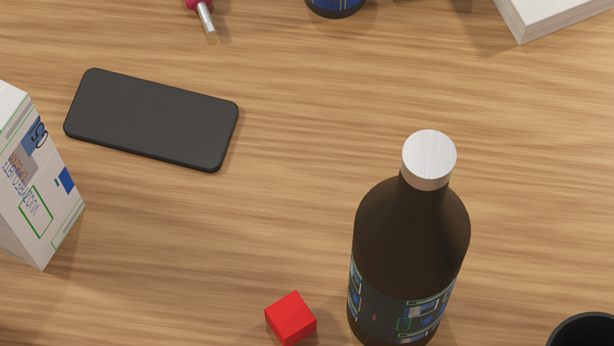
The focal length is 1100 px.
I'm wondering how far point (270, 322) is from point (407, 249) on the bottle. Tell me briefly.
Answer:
Roughly 21.3 centimeters.
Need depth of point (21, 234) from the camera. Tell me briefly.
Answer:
About 82.7 centimeters from the camera.
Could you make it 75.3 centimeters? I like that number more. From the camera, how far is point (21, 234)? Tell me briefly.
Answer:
Looks like 82.7 centimeters.
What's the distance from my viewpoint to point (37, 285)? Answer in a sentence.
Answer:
I'd say 89.4 centimeters.
